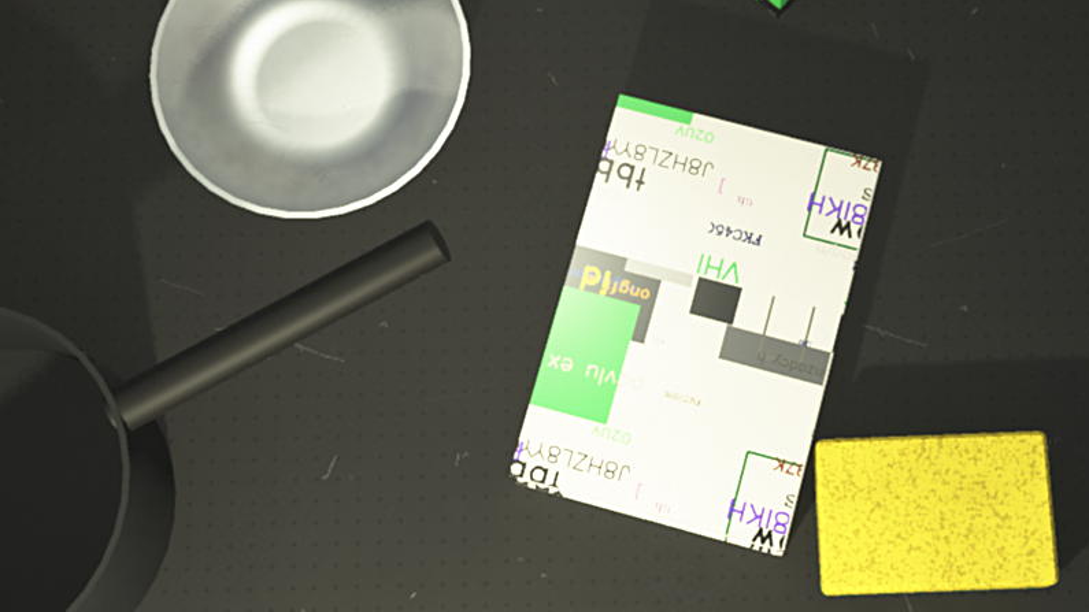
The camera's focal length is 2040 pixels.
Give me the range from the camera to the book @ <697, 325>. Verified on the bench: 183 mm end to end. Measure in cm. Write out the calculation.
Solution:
True size: about 18.3 cm (from the question)
Opposite edges: (645, 517), (746, 128)
Size in the image = sqrt((746 - 645)^2 + (517 - 128)^2) = 402 px
Distance from the camera = focal length * true size / size in the image = 2040 * 18.3 / 402 = 92.9 cm
